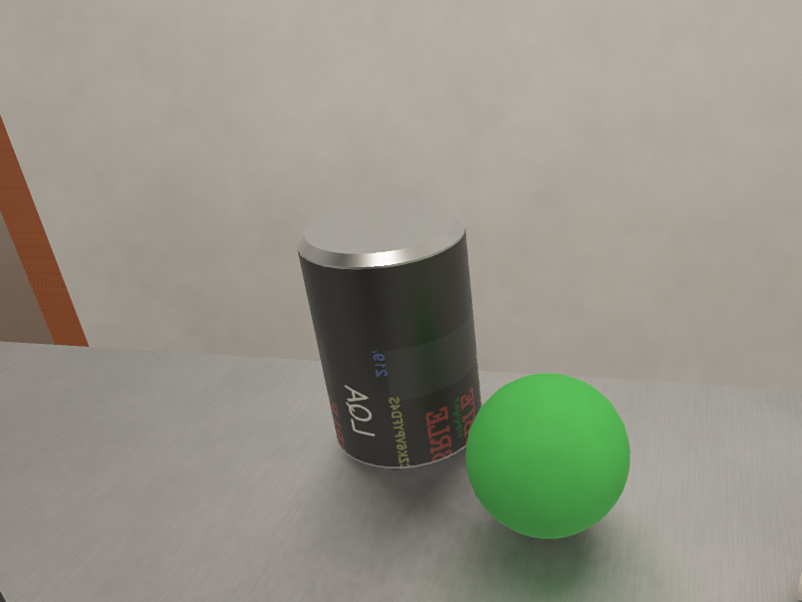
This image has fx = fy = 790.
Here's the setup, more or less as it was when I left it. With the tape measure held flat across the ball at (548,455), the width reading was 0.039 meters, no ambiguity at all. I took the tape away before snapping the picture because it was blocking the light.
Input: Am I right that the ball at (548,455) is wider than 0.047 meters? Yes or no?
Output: No
